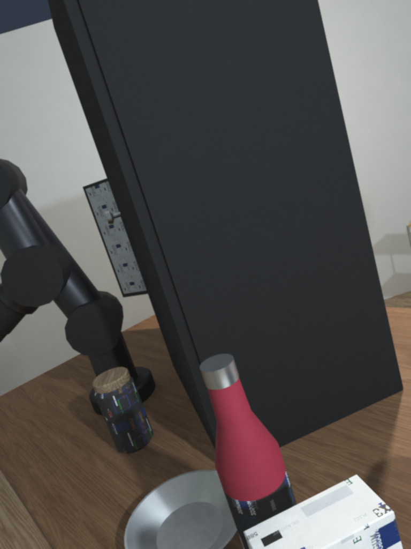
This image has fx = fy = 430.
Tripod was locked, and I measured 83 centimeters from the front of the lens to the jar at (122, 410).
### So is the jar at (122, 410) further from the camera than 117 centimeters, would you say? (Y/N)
N

